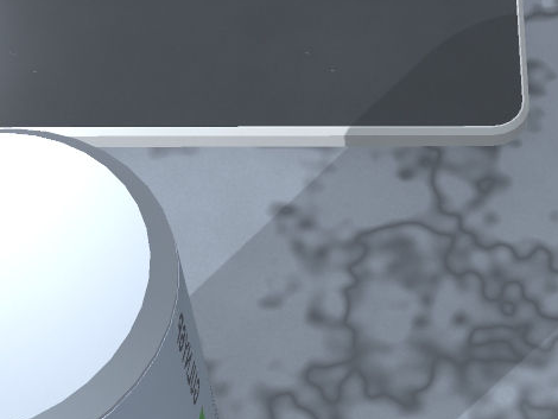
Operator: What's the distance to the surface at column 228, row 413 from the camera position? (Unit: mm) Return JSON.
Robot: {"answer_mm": 359}
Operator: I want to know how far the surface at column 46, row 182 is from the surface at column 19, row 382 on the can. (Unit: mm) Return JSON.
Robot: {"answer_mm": 38}
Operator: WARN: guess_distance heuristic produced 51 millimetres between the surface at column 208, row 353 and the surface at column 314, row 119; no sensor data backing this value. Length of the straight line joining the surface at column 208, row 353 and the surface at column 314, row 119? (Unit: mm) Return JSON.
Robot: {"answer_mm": 73}
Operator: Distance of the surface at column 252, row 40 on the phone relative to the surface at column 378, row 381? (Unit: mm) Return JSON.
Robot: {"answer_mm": 111}
